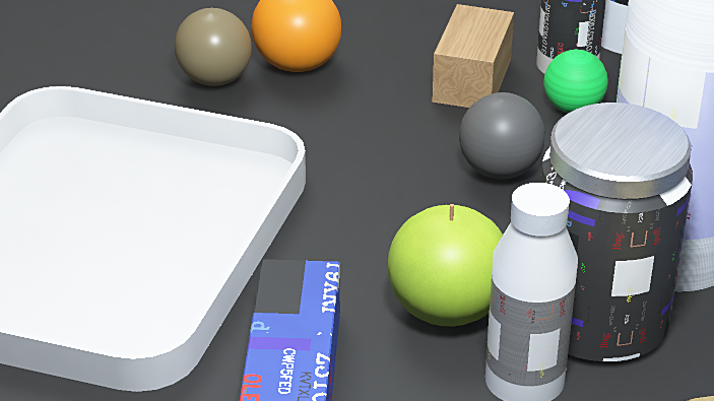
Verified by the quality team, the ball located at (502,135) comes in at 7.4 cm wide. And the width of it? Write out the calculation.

Real size = 7.4 cm, as given
Answer: 7.4 cm
